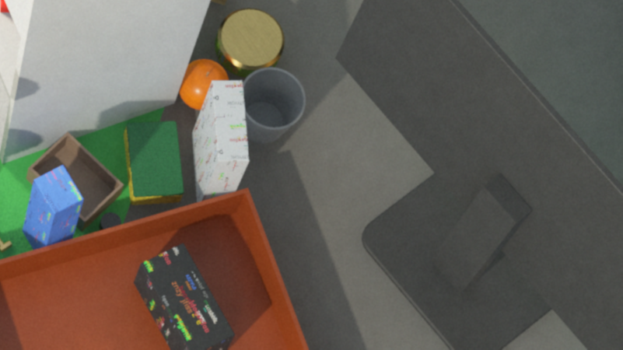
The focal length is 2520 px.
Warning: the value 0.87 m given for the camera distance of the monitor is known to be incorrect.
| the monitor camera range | 2.89 m |
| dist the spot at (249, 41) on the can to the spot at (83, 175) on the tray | 0.27 m |
